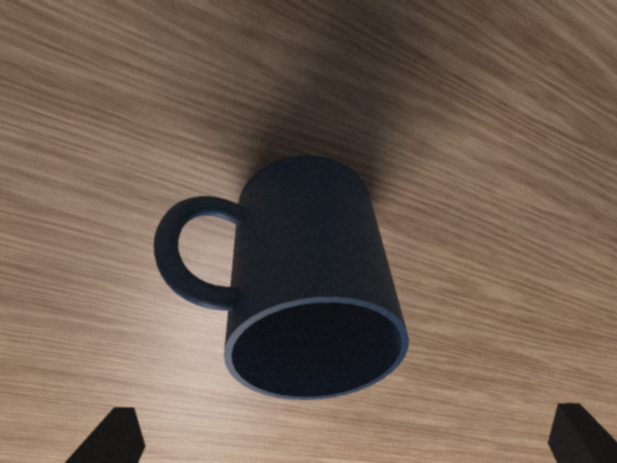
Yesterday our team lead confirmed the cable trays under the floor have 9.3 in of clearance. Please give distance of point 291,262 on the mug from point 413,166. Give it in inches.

4.1 in.

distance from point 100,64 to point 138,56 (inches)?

0.7 in.

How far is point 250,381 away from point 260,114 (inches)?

4.9 in.

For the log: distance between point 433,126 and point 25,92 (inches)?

7.5 in.

